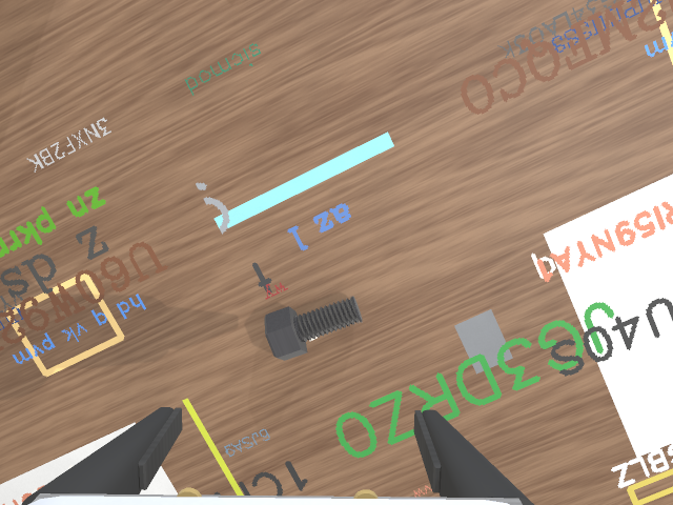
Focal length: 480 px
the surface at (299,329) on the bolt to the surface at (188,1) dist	0.18 m
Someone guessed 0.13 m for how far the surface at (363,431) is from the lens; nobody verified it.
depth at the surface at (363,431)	0.29 m
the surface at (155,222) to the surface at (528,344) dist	0.23 m
